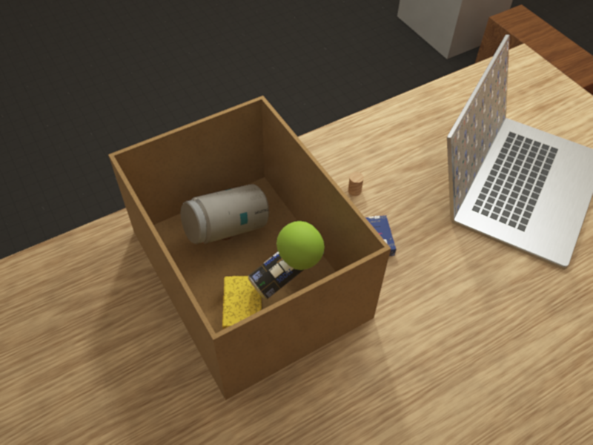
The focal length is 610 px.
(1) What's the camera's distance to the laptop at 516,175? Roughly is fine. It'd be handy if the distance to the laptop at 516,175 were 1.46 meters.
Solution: The camera is 1.3 meters from the laptop at 516,175.
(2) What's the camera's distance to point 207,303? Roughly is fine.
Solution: Close to 1.11 meters.
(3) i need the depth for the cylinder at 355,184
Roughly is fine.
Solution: It's about 1.25 meters away.
